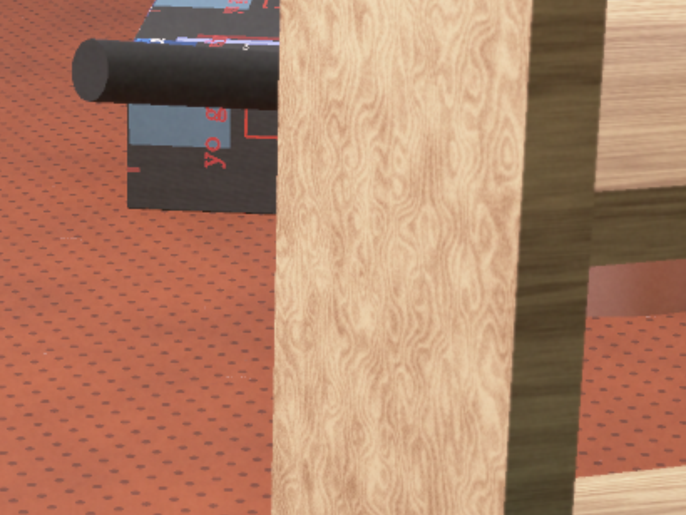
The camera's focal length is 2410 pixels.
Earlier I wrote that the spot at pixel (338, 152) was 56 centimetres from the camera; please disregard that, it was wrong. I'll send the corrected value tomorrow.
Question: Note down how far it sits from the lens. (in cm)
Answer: approx. 64.3 centimetres

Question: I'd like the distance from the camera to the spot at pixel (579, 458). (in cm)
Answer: approx. 82.3 centimetres

